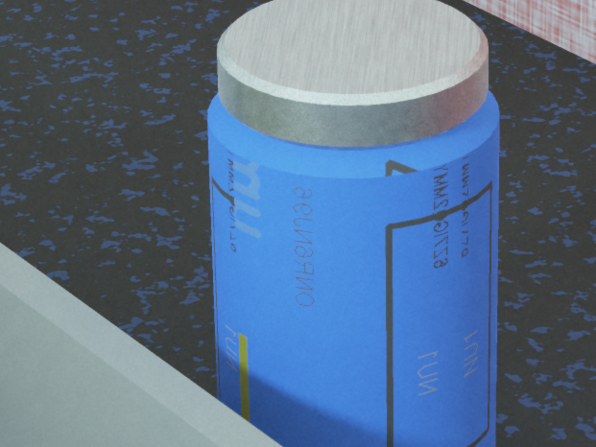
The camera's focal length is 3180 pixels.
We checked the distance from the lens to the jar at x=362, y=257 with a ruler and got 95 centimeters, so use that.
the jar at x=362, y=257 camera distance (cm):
95
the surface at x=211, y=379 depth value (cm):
112.1
